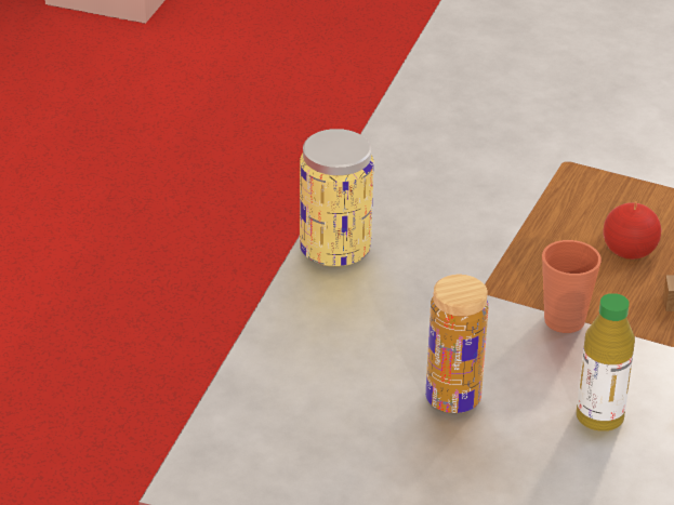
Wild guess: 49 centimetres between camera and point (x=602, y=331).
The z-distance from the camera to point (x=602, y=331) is 200 centimetres.
